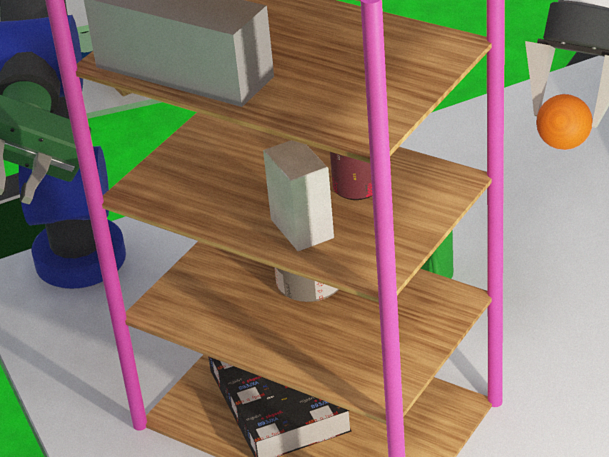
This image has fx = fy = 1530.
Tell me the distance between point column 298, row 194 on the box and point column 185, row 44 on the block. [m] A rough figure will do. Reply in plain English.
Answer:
It's about 0.2 m.
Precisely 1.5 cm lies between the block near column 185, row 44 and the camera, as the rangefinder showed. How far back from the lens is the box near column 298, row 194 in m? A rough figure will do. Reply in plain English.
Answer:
Roughly 1.5 m.
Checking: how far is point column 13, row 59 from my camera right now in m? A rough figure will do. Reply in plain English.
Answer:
Its depth is about 1.8 m.
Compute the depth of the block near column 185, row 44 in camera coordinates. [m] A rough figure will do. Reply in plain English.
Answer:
Roughly 1.5 m. The 1.5 cm figure must have the wrong number or unit.
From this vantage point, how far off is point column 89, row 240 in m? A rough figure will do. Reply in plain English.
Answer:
I'd say 2.1 m.
